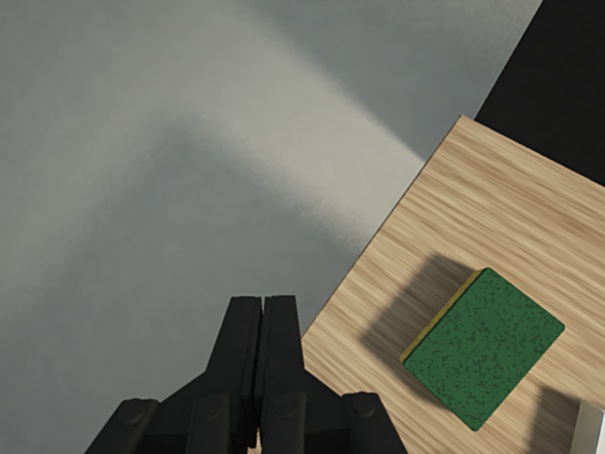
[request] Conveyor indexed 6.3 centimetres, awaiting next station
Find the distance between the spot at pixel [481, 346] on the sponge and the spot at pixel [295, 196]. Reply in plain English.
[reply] A straight line from the spot at pixel [481, 346] on the sponge to the spot at pixel [295, 196] would be 92.2 centimetres long.
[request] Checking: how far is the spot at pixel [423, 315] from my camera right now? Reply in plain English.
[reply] The spot at pixel [423, 315] has a depth from the camera of 28.4 centimetres.
